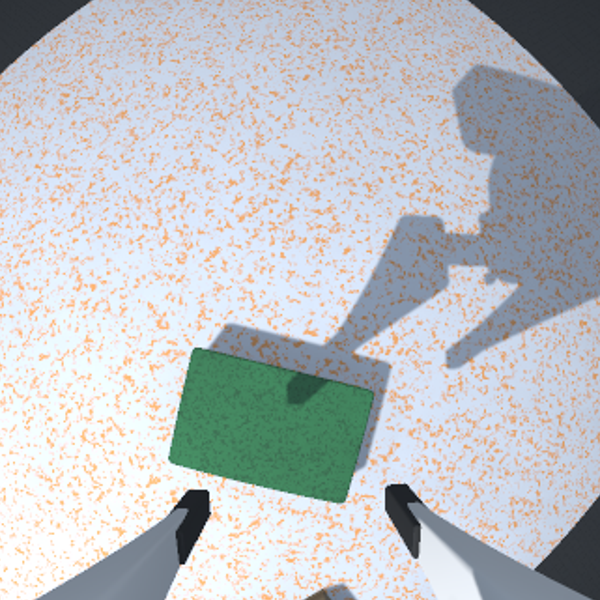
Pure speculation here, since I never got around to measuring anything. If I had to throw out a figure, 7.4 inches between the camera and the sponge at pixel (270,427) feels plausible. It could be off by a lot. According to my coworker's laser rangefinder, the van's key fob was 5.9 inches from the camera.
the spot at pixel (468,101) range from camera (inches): 11.7
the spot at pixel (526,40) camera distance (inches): 49.1
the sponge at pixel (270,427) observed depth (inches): 8.4
